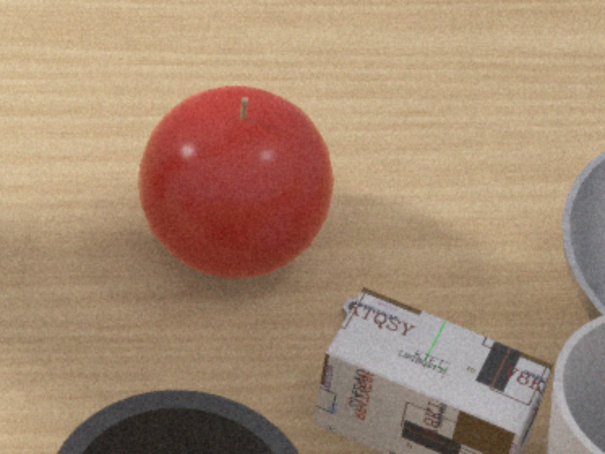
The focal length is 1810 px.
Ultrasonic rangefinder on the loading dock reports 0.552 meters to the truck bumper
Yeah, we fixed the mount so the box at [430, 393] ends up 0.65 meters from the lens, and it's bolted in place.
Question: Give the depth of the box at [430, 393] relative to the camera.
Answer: 0.65 meters

